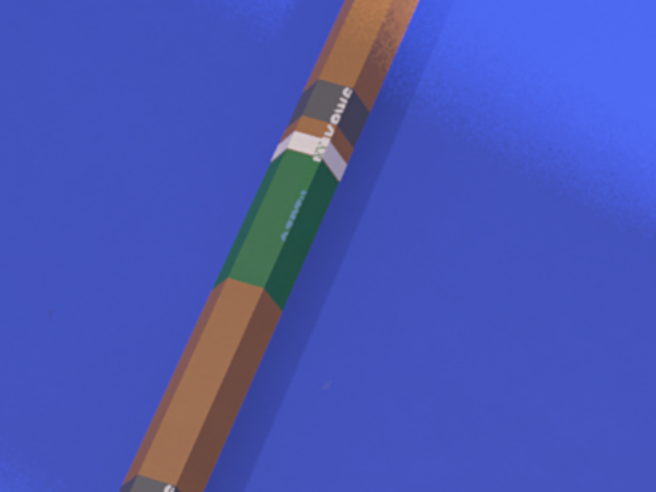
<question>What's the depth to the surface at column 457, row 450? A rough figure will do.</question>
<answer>34 cm.</answer>
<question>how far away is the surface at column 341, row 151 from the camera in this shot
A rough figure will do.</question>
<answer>36 cm.</answer>
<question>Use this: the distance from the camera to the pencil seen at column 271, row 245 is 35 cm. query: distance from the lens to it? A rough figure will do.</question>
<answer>35 cm.</answer>
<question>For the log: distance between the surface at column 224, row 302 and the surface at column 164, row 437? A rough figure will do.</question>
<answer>2 cm.</answer>
